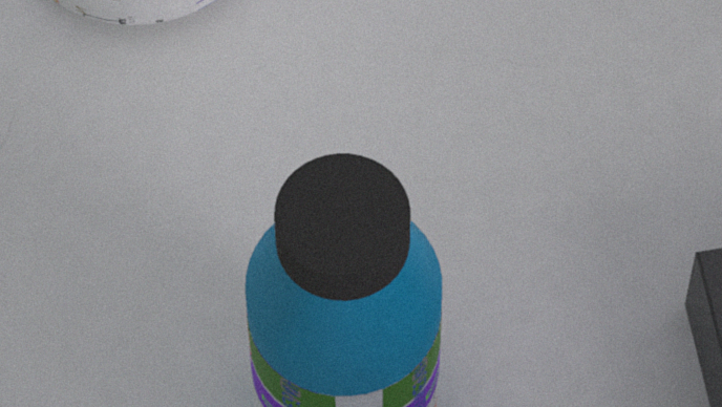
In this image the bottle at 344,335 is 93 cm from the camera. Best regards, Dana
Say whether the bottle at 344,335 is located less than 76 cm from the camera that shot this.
No
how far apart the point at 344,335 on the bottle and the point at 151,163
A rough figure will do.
19 cm
